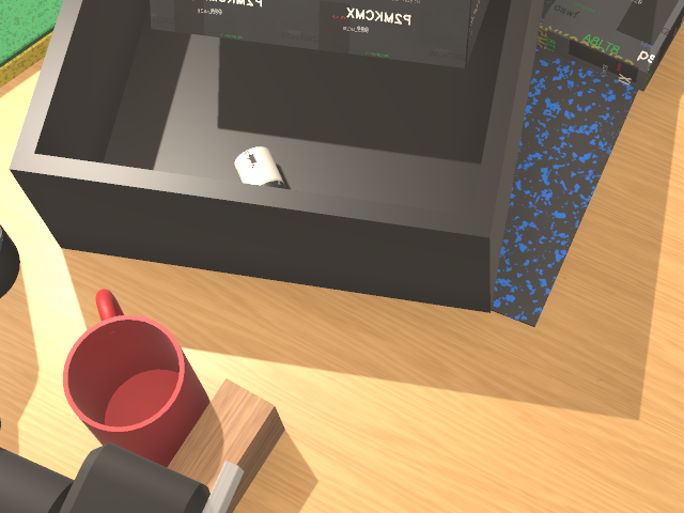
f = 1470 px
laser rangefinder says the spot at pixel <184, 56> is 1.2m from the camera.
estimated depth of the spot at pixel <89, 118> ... 1.122m
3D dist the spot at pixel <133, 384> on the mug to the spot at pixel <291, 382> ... 0.117m
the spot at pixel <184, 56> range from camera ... 1.2m
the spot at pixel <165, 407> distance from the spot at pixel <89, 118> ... 0.266m
